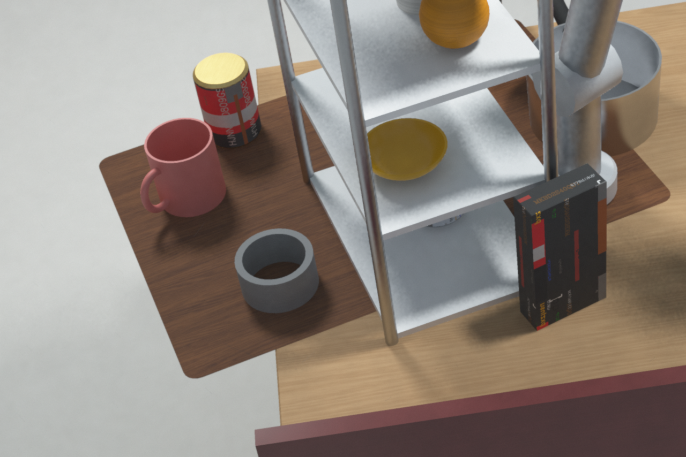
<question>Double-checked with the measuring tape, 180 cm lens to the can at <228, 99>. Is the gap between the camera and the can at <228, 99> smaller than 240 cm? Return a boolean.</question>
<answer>True</answer>
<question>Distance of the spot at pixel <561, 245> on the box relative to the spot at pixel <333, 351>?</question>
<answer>28 cm</answer>
